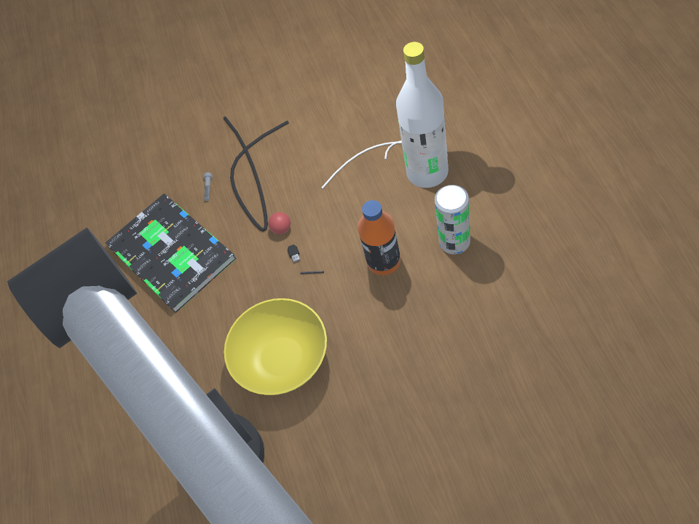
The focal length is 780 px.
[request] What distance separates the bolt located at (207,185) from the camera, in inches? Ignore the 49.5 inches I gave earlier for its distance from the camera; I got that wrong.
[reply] around 57.8 inches
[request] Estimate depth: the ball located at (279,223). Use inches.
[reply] around 53.9 inches
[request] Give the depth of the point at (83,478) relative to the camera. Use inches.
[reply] around 48.3 inches
